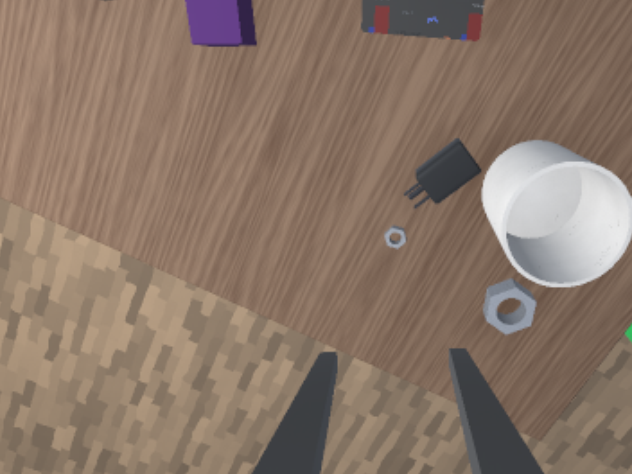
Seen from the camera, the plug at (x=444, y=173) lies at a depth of 0.359 meters.
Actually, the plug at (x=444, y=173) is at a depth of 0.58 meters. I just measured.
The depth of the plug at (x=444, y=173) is 0.58 meters.
